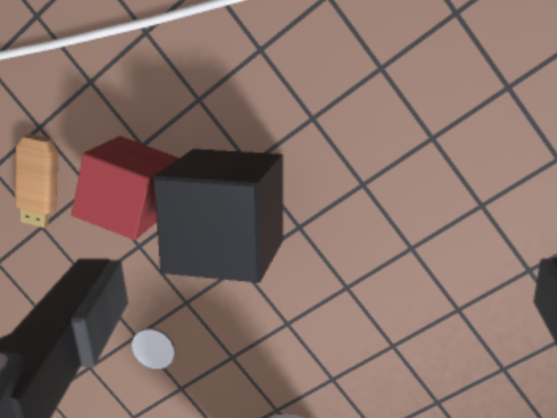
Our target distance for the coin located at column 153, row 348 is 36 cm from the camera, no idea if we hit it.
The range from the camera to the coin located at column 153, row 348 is 33 cm.
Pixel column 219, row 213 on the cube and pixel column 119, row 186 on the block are 5 cm apart.
